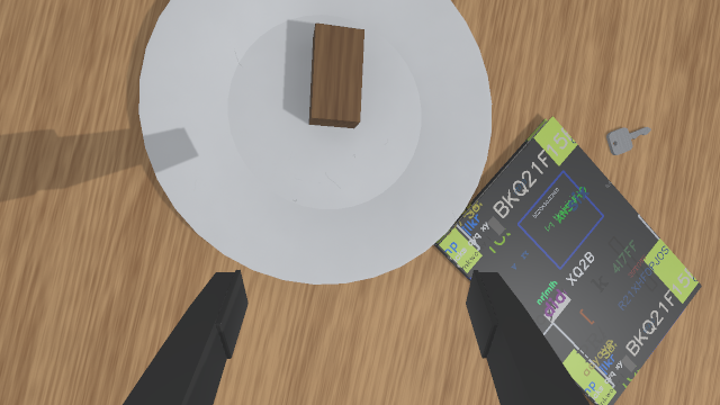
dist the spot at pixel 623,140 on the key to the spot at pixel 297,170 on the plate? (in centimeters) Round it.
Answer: 28 cm
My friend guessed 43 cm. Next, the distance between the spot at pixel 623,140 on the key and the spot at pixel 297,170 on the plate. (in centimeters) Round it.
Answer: 28 cm
